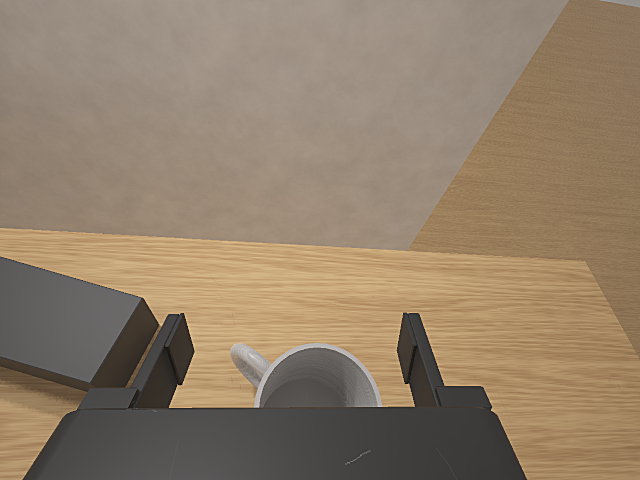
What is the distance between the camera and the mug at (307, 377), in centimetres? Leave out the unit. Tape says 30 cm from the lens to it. 30
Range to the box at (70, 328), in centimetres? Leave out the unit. 24.7
